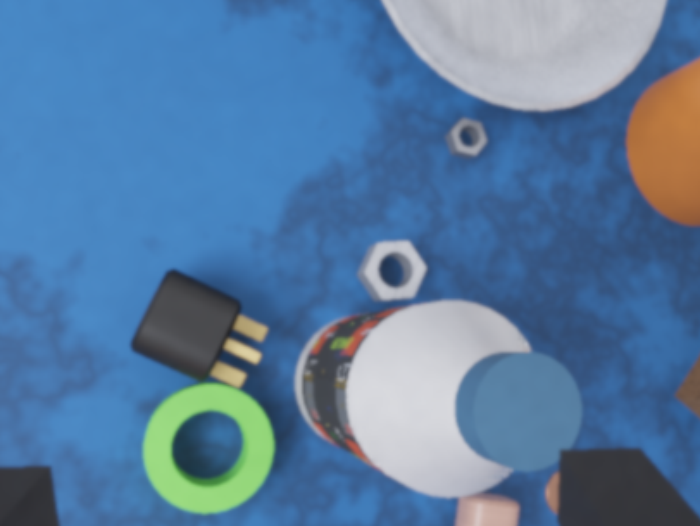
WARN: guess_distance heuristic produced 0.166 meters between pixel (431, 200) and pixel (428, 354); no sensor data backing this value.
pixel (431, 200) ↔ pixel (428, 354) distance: 0.16 meters
